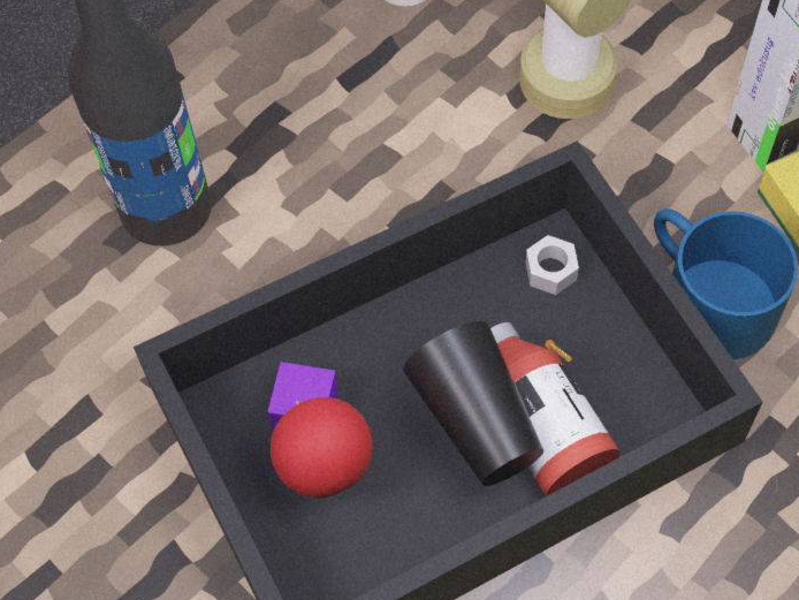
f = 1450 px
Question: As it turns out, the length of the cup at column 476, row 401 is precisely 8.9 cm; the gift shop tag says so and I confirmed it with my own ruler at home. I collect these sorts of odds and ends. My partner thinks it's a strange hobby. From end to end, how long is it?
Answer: 8.9 cm.

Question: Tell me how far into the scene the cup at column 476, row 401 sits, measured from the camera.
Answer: That's 79.8 cm.

